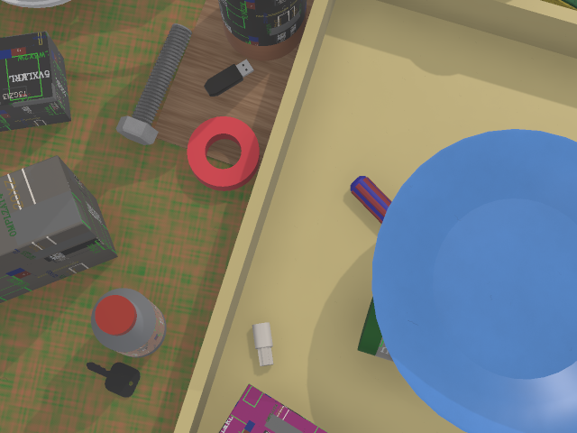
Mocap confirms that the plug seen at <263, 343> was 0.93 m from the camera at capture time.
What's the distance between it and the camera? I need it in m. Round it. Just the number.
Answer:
0.93
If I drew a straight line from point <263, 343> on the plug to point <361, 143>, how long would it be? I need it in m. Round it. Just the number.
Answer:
0.2
